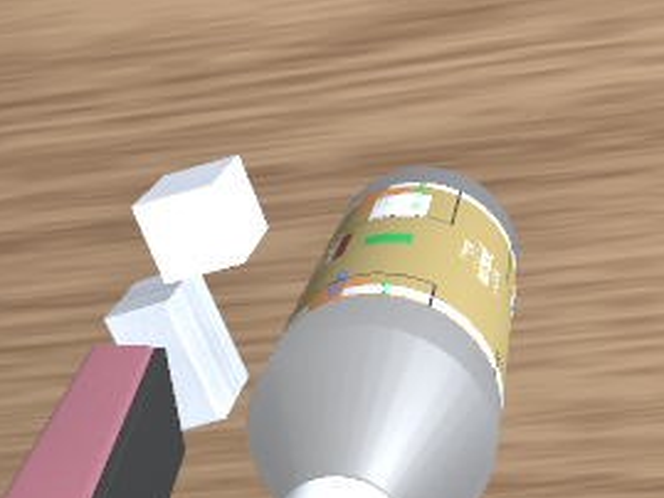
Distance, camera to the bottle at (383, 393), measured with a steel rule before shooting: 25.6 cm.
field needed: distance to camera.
25.6 cm
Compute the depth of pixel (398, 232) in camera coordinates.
31.6 cm
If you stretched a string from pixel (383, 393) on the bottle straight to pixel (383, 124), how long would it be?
13.1 cm
